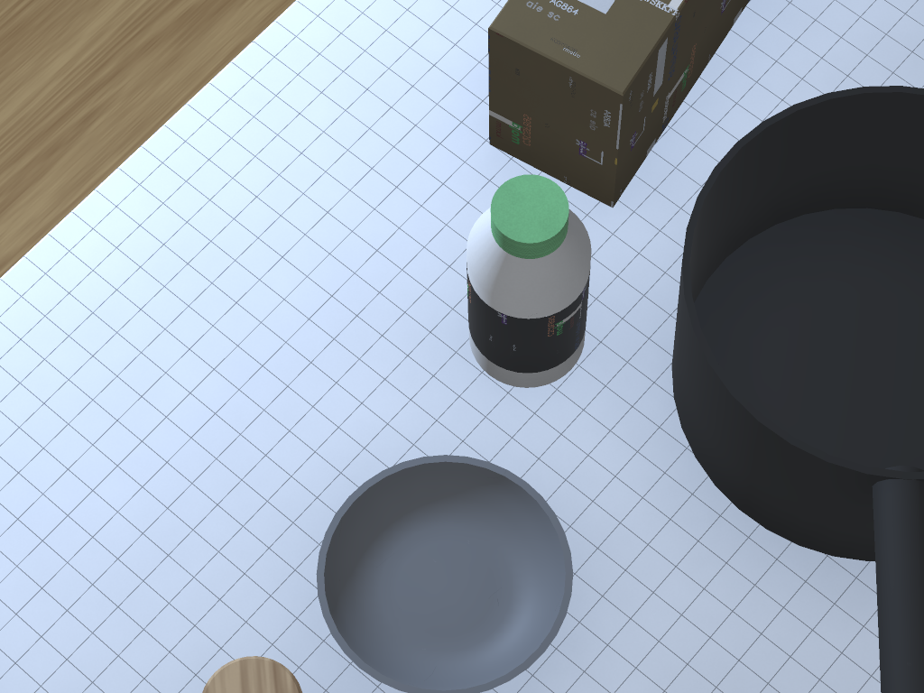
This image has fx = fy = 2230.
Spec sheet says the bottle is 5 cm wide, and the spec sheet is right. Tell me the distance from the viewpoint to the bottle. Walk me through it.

True size ≈ 5.0 cm (as stated)
Edges: (467, 281), (588, 281)
Apparent size = 588 − 467 = 121 px
Distance = focal length × true size / apparent size = 2230 × 5.0 / 121 = 92.1 cm
